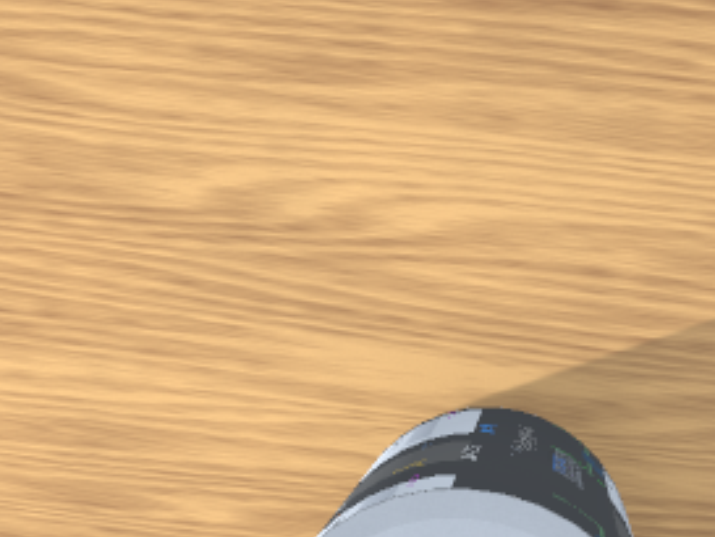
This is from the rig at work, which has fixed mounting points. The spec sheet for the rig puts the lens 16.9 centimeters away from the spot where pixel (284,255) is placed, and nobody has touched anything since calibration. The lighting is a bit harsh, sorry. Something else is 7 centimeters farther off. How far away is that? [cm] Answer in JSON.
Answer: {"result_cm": 23.9}
